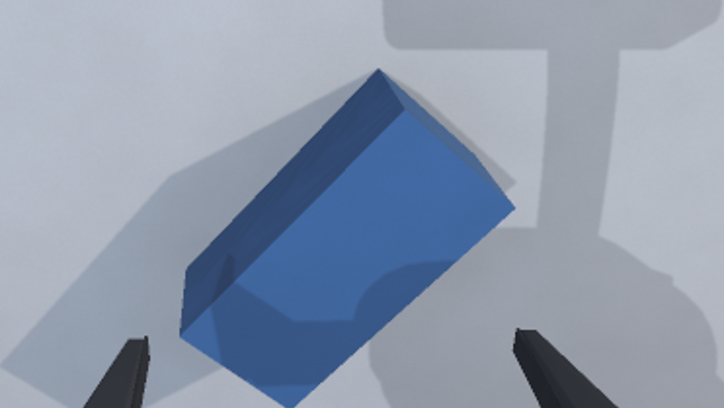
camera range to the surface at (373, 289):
197 mm
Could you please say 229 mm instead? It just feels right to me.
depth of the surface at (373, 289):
197 mm
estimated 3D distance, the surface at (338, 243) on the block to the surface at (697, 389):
159 mm
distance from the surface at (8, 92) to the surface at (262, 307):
90 mm
